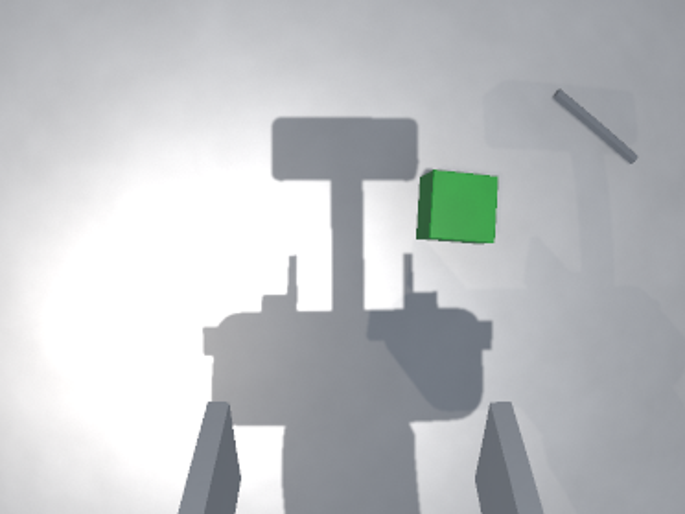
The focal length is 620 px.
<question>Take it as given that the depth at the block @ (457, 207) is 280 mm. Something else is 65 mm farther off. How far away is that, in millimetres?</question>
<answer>345 mm</answer>
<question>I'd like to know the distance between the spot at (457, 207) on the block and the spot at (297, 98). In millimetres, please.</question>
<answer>98 mm</answer>
